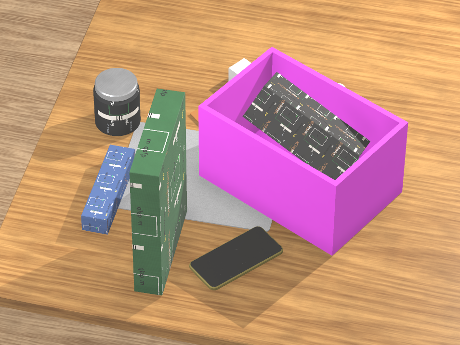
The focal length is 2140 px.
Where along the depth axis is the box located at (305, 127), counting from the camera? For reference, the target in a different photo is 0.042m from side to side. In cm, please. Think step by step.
Actual size ~ 9.8 cm
Edges: (289, 151), (322, 106)
Size in the image = sqrt((322 - 289)**2 + (151 - 106)**2) = 56 px
Depth = focal length * actual size / size in the image = 2140 * 9.8 / 56 = 374.5 cm
